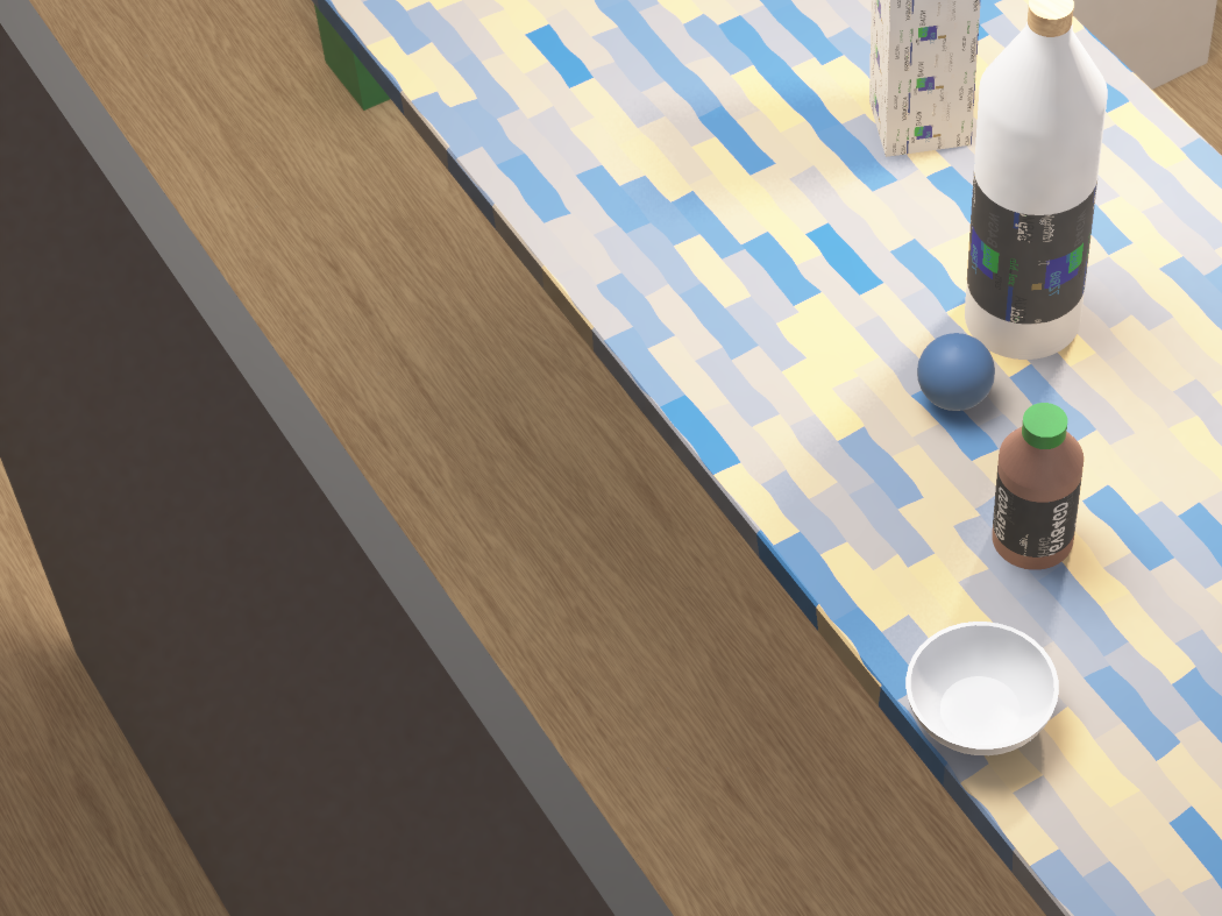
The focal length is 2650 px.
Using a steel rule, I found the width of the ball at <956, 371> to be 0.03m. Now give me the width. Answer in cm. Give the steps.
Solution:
Physical size ≈ 3.0 cm (as stated)
No estimate is needed, so the answer is 3.0 cm.
